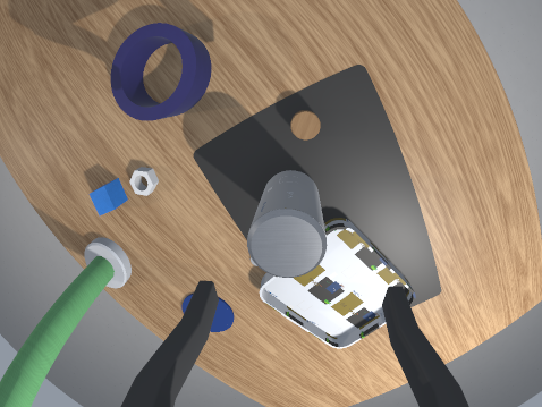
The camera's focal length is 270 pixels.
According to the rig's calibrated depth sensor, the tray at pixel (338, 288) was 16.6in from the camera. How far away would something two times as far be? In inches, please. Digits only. 33.2
